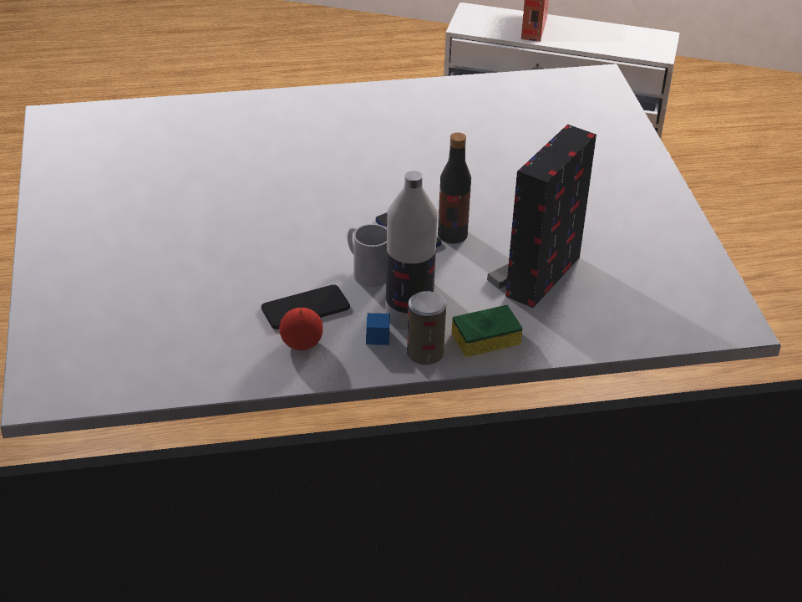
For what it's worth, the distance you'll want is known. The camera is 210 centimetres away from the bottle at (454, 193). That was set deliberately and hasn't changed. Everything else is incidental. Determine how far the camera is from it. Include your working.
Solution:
Distance from the camera ≈ 210.0 cm (from the question)
Answer: 210.0 cm
